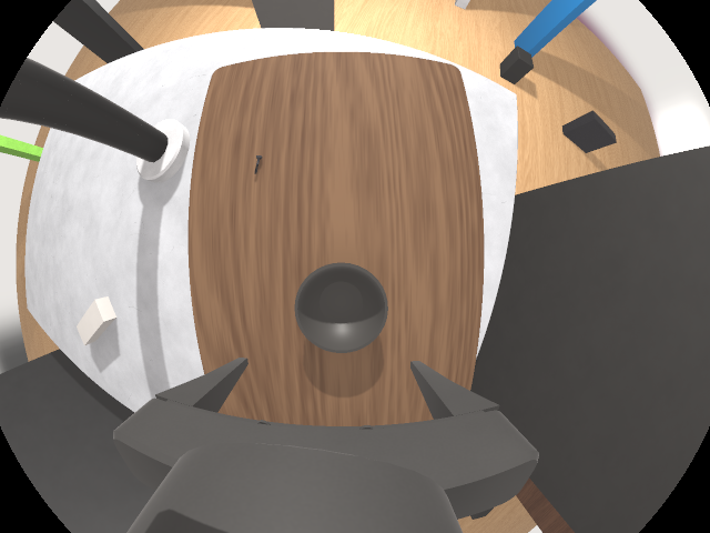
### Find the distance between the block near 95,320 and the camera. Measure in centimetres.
Roughly 21.6 cm.

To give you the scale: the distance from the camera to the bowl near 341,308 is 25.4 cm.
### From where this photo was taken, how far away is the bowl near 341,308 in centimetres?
The stated value is 25.4 cm.

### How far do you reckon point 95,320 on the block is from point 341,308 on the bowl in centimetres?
It comes to 38.5 cm.

